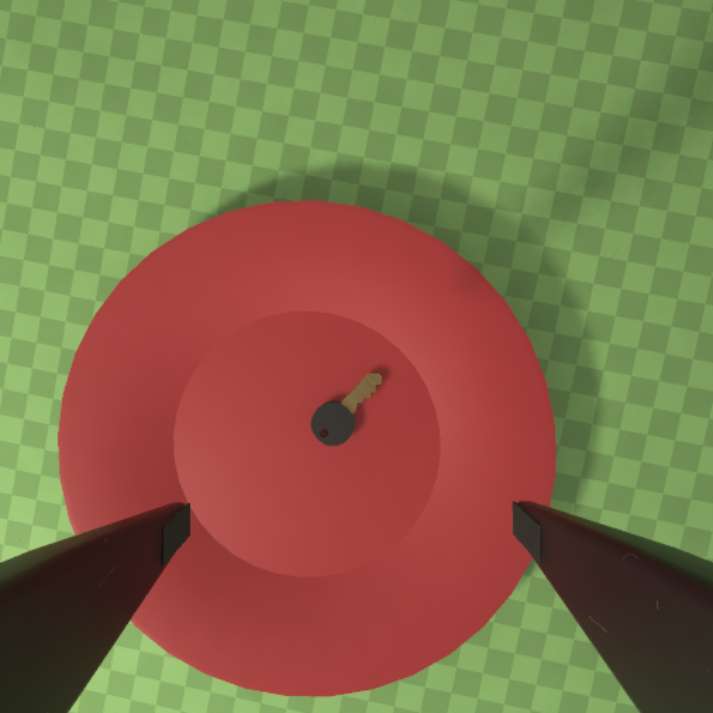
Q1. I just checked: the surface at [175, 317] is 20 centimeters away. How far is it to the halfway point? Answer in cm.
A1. It works out to 10 centimeters.

